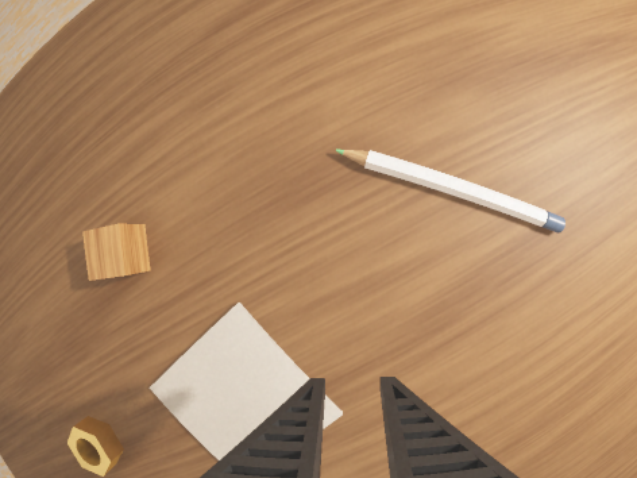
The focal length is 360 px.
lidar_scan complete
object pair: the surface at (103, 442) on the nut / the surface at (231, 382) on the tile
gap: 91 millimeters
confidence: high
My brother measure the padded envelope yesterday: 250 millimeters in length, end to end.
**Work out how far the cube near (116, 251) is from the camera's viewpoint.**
140 millimeters

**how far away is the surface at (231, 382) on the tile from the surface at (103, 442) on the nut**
91 millimeters

